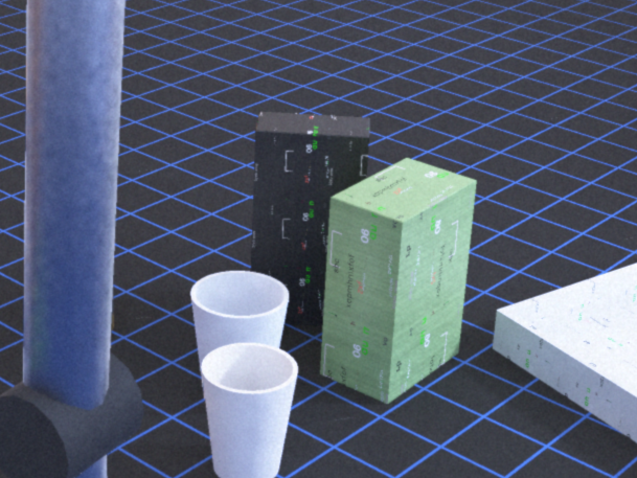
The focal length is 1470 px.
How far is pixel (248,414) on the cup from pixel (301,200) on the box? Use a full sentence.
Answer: Taking depth into account, pixel (248,414) on the cup and pixel (301,200) on the box are 244 mm apart.
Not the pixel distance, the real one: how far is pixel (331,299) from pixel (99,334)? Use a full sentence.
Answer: The distance from pixel (331,299) to pixel (99,334) is 330 mm.
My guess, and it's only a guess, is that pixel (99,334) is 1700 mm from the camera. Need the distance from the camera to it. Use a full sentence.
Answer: Pixel (99,334) has a depth from the camera of 823 mm.
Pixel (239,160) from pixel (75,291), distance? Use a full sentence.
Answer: A string stretched from pixel (239,160) to pixel (75,291) would measure 743 mm.
